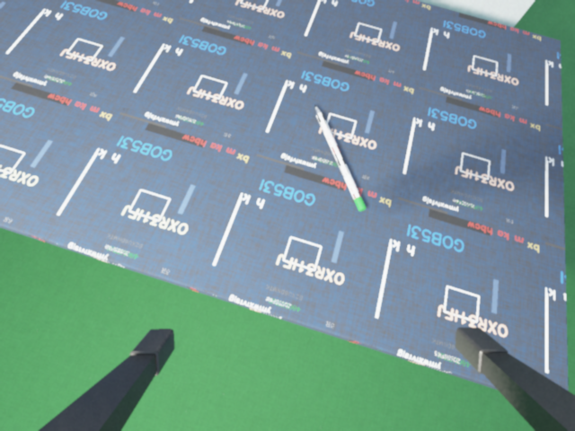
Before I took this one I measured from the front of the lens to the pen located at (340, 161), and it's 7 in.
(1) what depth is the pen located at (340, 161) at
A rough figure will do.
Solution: 7 in
